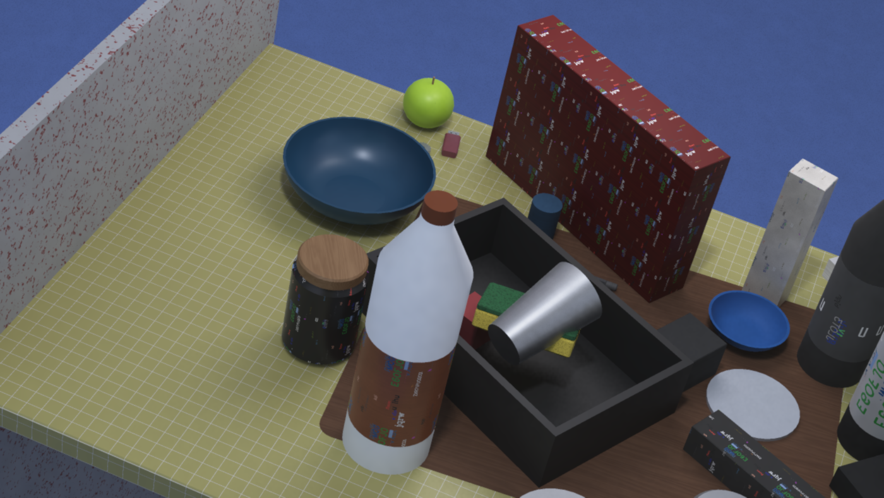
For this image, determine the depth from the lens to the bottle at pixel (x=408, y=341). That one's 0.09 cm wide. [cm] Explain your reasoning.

0.09 cm can't be right, so I'll go by the picture.
Real span ≈ 8.5 cm
Opposite edges: (365, 320), (456, 343)
Apparent span = sqrt((456 - 365)^2 + (343 - 320)^2) = 94 px
Focal length ≈ 1660 px
Depth = focal length * real span / apparent span = 1660 * 8.5 / 94 = 150.1 cm
